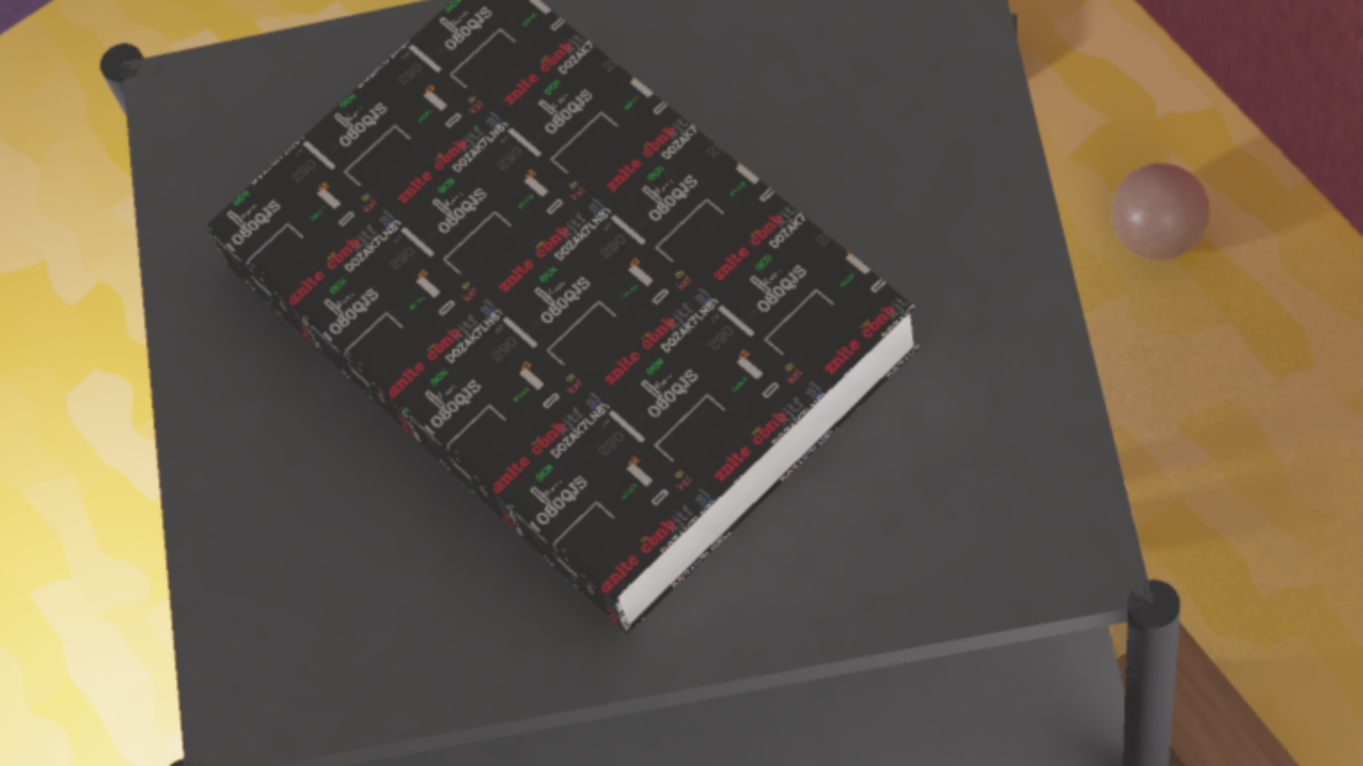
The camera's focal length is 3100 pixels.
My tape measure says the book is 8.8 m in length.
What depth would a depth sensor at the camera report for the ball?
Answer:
69.7 inches.
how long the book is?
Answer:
I think there's been a mix-up: it looks like 8.8 inches, not 8.8 m.
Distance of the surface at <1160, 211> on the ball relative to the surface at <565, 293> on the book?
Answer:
28.9 inches.
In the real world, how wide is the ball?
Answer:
2.2 inches.
